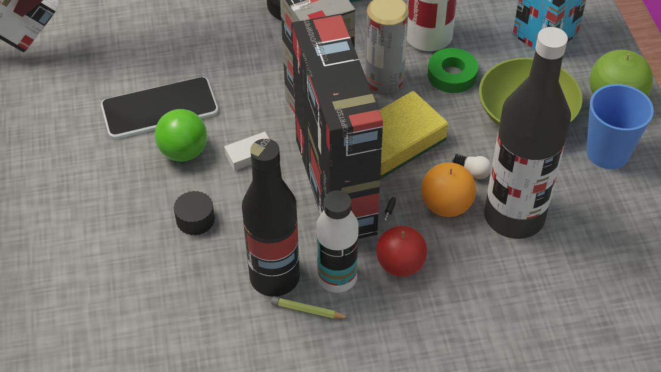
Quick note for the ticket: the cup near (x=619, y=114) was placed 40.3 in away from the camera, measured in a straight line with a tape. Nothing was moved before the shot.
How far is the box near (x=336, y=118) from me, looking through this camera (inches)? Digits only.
33.8
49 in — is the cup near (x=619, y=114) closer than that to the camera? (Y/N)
Y
